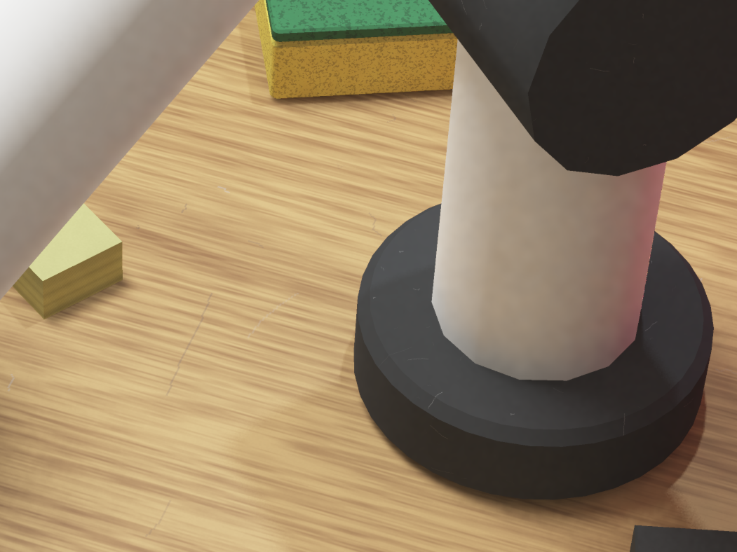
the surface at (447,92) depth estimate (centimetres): 112
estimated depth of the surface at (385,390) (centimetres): 97
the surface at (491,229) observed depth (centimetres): 93
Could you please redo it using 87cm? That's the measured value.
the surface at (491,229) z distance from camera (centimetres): 87
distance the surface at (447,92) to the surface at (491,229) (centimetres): 19
